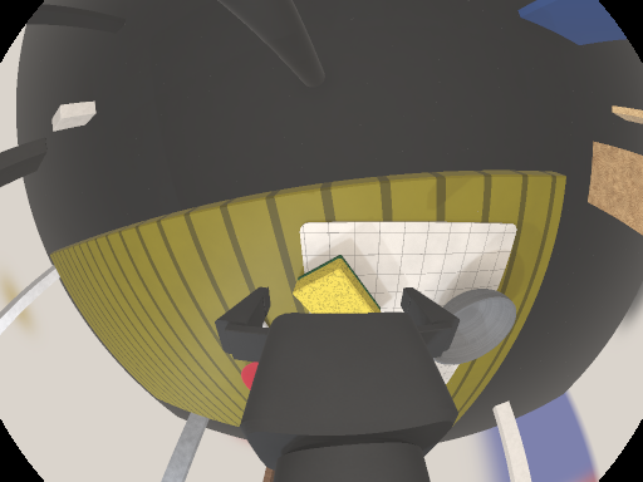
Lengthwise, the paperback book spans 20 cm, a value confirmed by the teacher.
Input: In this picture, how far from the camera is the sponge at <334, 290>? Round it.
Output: 22 cm.
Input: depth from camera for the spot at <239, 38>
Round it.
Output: 65 cm.
